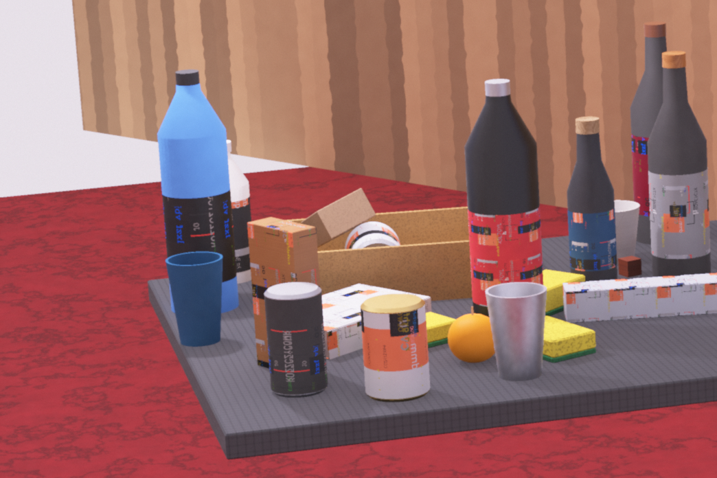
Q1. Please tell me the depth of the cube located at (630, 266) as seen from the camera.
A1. roughly 3.6 m

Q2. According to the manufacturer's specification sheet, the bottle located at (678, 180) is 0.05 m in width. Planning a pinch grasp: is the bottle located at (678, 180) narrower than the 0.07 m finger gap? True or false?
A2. true

